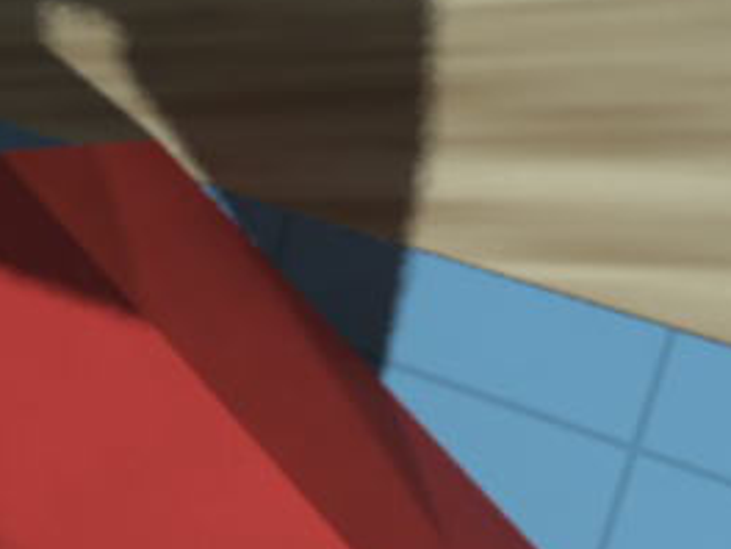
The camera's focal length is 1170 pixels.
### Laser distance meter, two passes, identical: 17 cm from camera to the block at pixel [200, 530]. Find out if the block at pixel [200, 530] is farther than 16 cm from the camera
Yes

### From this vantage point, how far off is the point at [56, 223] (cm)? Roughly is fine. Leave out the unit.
17

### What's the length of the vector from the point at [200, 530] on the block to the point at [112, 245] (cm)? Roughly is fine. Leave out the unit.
4

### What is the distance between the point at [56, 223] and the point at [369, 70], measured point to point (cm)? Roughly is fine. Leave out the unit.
7

